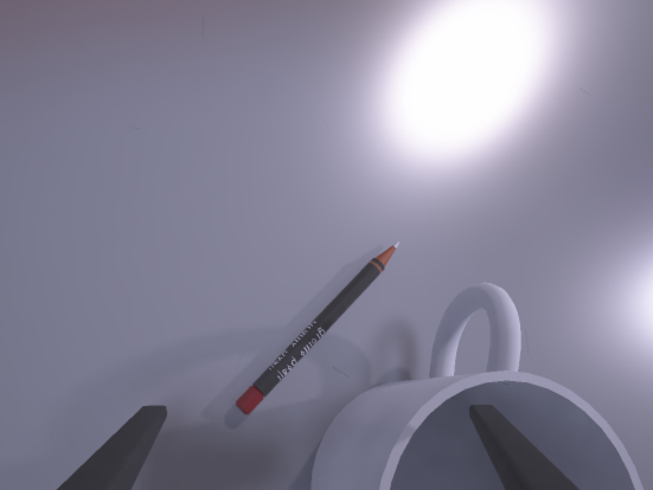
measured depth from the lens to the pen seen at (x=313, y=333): 22.4 cm
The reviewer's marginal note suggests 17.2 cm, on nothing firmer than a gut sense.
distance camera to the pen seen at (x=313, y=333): 22.4 cm
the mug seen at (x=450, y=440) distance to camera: 22.9 cm
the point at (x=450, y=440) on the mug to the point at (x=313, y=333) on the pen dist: 7.7 cm
